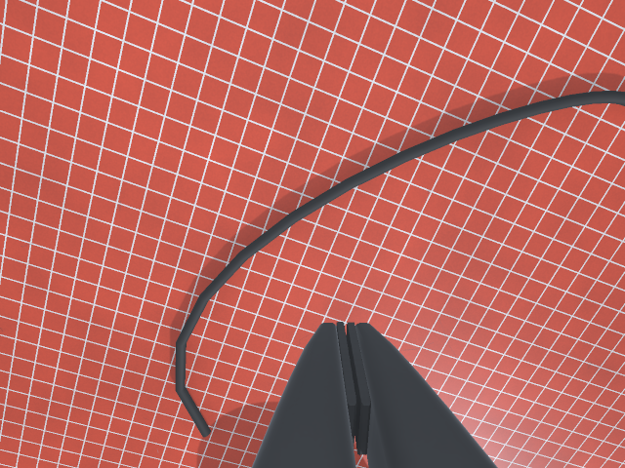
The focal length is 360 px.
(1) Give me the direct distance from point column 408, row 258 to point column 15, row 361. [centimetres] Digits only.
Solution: 18.8
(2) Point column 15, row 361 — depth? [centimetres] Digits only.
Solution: 16.8
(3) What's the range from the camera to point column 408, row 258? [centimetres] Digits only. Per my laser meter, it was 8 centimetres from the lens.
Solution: 8
